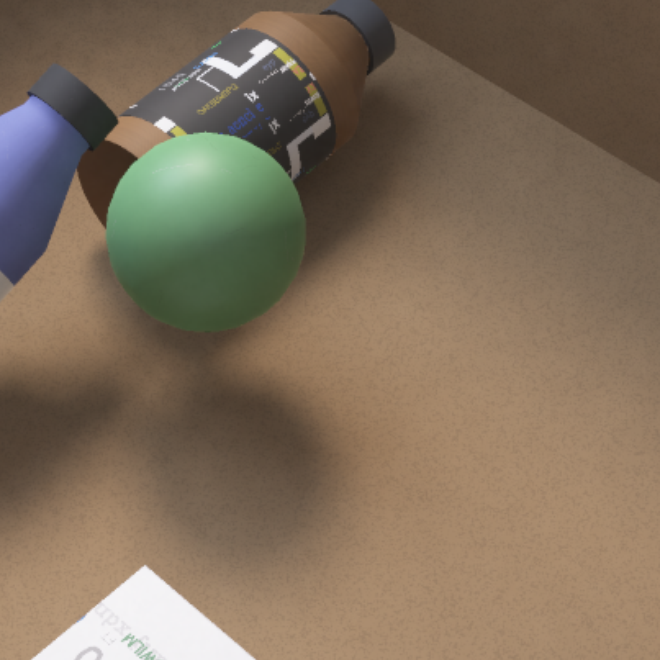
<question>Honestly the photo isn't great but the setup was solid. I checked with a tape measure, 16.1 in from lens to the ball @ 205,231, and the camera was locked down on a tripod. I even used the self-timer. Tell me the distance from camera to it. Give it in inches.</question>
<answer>16.1 in</answer>
